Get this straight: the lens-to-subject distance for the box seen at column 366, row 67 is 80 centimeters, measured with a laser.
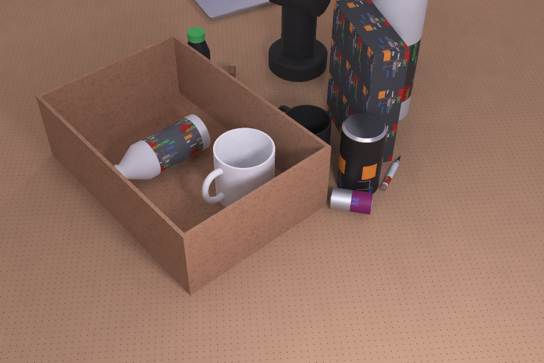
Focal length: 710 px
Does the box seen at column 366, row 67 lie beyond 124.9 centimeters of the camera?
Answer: No
